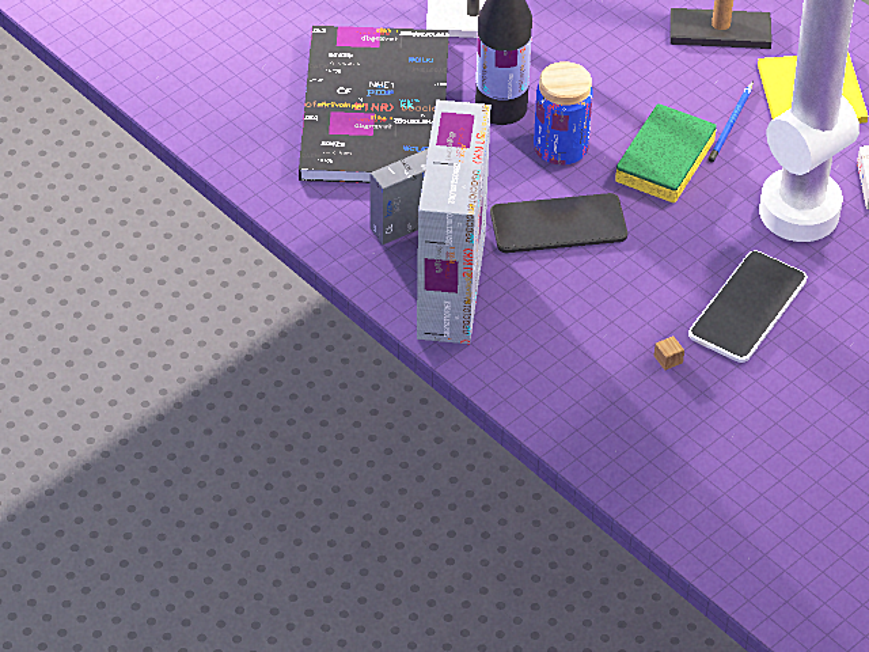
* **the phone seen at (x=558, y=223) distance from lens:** 3.03 m
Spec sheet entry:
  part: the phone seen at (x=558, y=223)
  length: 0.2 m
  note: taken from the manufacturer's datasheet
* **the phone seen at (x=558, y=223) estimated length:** 0.2 m
